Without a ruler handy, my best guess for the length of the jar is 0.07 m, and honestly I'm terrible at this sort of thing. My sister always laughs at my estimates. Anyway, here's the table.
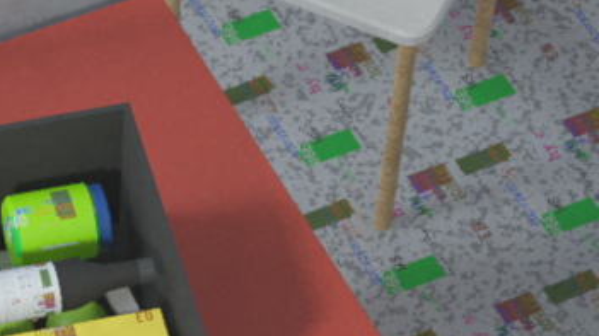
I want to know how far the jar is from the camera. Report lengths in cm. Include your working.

Real span: about 12.5 cm
Edges: (6, 234), (110, 216)
Span in pixels = sqrt((110 - 6)^2 + (234 - 216)^2) = 106 px
Focal length: about 3290 px
Distance = focal length * real span / span in pixels = 3290 * 12.5 / 106 = 388.0 cm
